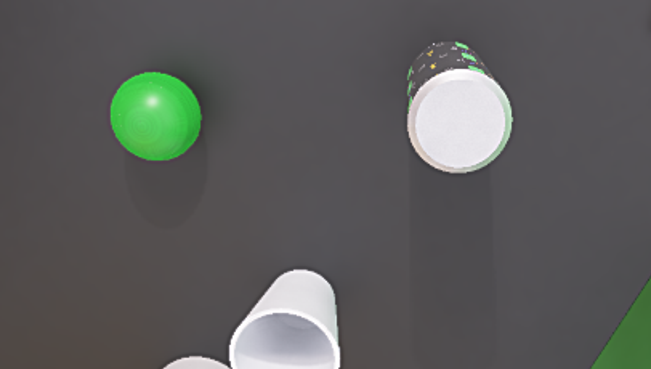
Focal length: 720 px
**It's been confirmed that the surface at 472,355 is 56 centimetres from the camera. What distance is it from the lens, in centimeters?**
The camera is 56 cm from the surface at 472,355.

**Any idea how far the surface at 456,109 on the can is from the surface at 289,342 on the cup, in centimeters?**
I get 25.7 cm.

